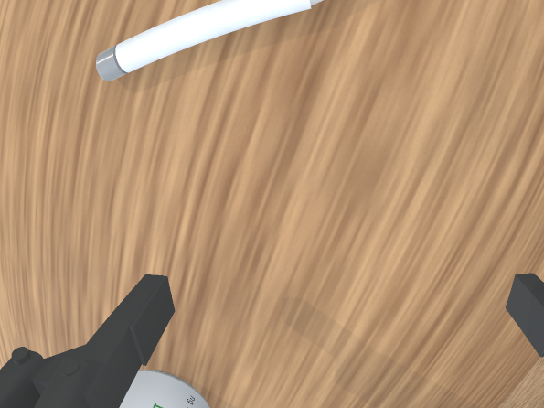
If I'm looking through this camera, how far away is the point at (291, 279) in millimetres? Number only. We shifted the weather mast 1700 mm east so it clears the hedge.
140
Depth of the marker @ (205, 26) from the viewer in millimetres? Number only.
103
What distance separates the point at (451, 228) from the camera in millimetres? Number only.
125
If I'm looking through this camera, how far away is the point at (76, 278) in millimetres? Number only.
154
